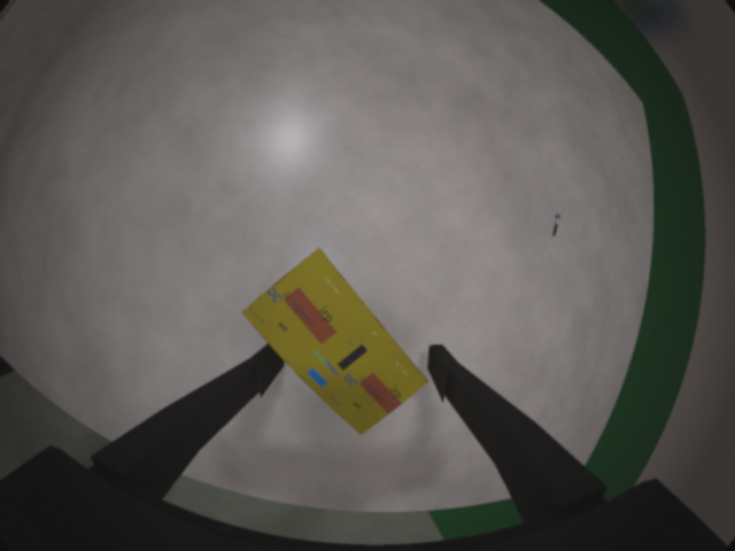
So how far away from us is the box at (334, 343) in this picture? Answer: 5.5 inches
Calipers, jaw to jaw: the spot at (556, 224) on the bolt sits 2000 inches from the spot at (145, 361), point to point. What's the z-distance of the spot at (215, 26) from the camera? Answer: 5.4 inches
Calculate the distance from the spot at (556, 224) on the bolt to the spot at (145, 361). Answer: Roughly 13.3 inches. The 2000 inches figure must have the wrong number or unit.
